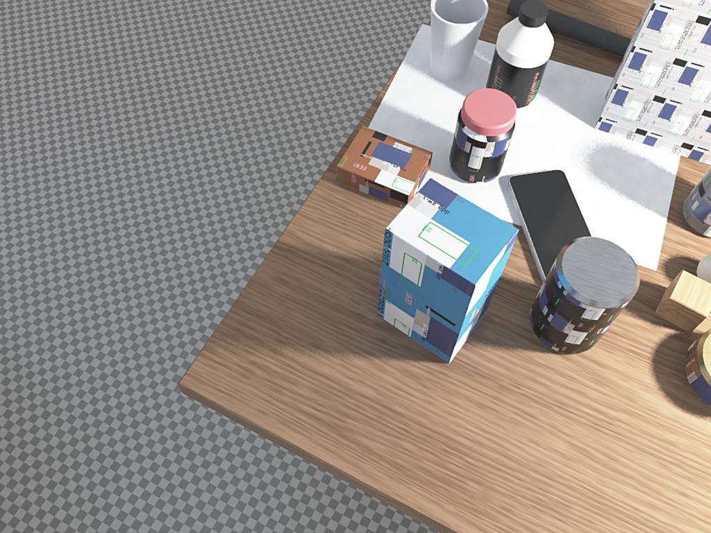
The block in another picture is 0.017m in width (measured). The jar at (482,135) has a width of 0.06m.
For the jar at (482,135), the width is 0.06m.
